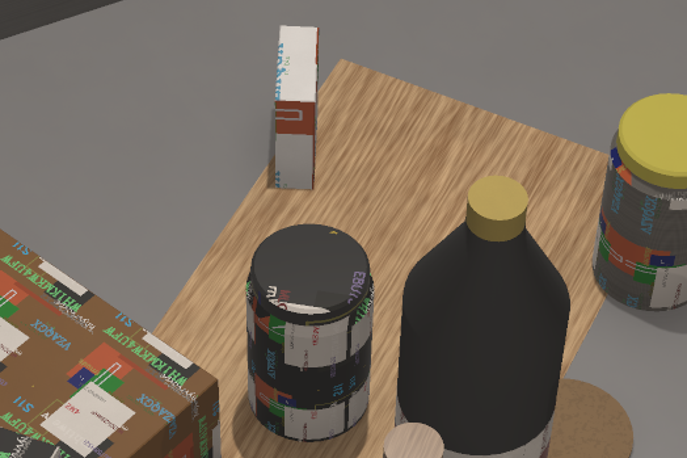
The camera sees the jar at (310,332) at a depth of 1.33 m.
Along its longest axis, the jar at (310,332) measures 0.14 m.
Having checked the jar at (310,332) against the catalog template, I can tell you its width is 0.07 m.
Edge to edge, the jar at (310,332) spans 0.07 m.
